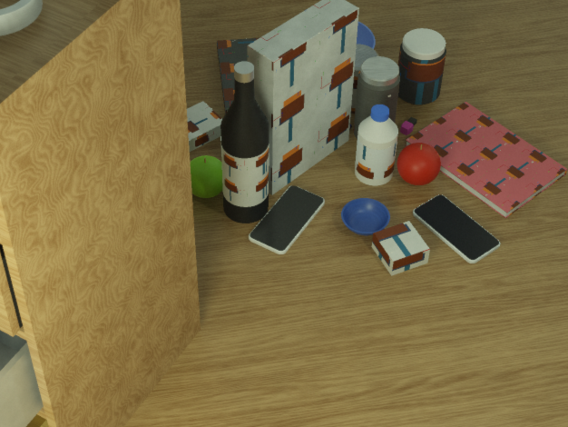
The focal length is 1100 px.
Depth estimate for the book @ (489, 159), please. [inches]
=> 75.7 in
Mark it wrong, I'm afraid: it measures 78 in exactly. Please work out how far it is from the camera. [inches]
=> 78 in
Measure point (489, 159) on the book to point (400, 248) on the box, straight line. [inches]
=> 11.7 in
